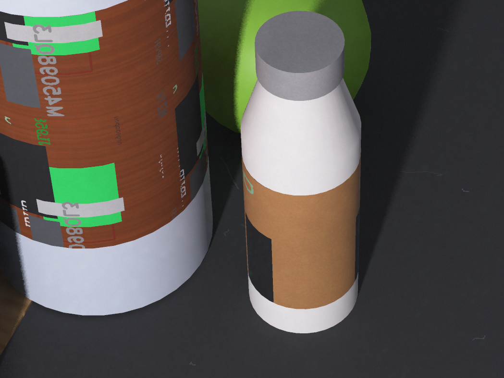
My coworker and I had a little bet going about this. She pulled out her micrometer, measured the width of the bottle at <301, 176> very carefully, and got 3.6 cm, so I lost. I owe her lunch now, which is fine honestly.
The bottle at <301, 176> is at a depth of 54.8 cm.
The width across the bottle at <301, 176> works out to 3.6 cm.
